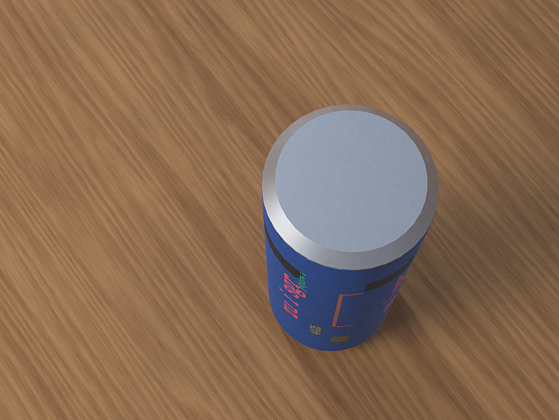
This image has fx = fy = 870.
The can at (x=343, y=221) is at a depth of 10 inches.
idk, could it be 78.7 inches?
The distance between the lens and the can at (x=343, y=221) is 10 inches.
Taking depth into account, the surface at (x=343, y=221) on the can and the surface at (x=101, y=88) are 8.1 inches apart.
